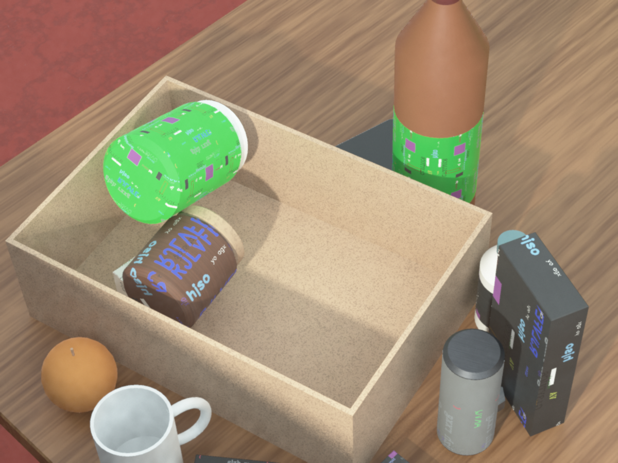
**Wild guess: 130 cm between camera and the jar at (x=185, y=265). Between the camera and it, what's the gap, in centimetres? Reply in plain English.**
The jar at (x=185, y=265) is at a depth of 123.5 cm.

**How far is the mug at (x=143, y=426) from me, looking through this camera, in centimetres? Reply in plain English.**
The range from the camera to the mug at (x=143, y=426) is 122.7 cm.

